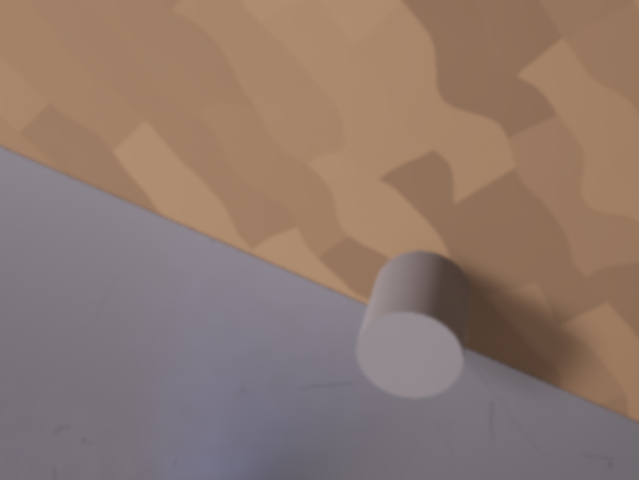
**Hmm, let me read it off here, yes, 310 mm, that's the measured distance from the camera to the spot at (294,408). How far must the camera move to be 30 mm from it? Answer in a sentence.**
That would be 280 mm.

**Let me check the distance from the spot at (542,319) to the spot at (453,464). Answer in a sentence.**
I get 78 mm.

